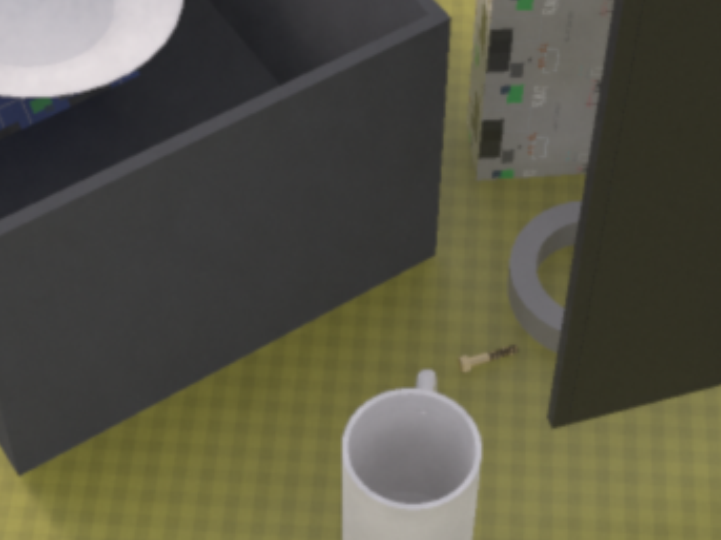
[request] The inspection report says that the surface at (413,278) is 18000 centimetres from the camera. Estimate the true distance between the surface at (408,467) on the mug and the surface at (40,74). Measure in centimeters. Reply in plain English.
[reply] About 32.5 centimetres.
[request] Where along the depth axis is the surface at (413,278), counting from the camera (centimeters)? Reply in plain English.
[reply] About 120.2 centimetres, going by the photo. Is 18000 centimetres a typo?
